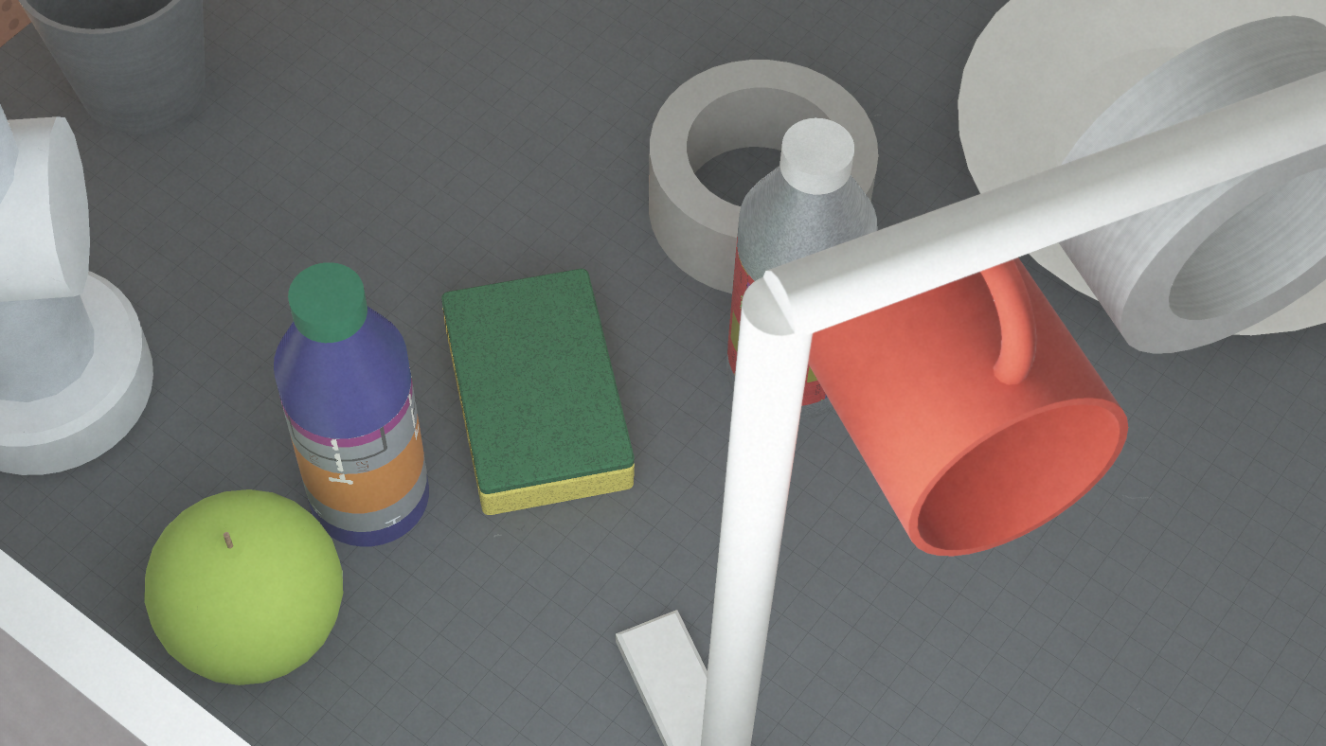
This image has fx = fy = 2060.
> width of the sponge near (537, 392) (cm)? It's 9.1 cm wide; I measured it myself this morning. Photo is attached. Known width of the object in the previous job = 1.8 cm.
9.1 cm.
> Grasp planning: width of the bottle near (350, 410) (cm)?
Approximately 6.8 cm.
